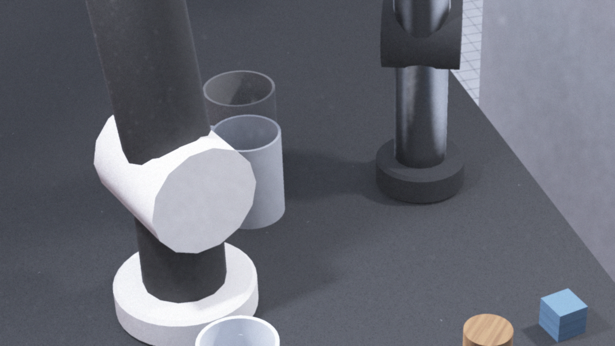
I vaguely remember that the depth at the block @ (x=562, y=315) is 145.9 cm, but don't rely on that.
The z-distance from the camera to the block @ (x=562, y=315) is 125.9 cm.
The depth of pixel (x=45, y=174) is 154.8 cm.
